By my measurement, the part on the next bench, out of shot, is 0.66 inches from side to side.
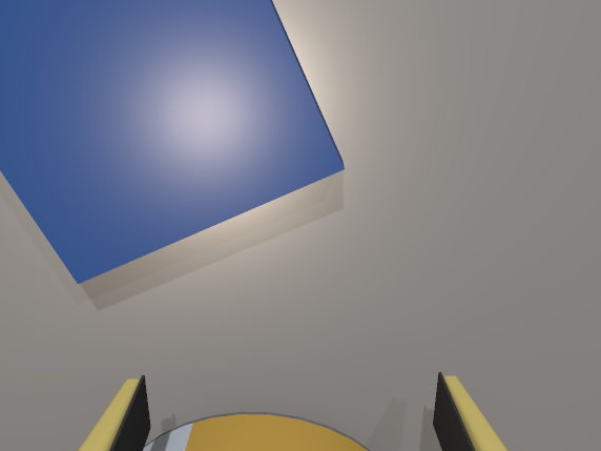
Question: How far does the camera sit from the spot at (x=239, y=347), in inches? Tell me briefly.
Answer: That's 5 inches.

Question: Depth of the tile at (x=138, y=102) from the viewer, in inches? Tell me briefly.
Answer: Approximately 4 inches.

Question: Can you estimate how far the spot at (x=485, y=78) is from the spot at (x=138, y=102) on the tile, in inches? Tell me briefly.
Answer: Roughly 3 inches in a straight line.

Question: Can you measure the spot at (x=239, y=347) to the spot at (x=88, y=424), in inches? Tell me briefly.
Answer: Straight line: 2 inches.

